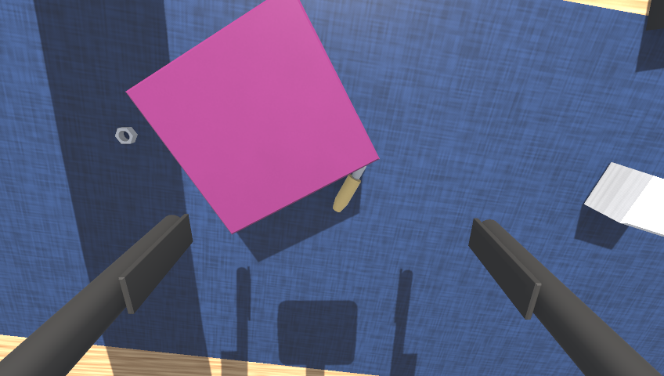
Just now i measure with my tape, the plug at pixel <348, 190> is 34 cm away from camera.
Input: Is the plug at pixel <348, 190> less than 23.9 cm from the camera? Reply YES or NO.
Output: NO
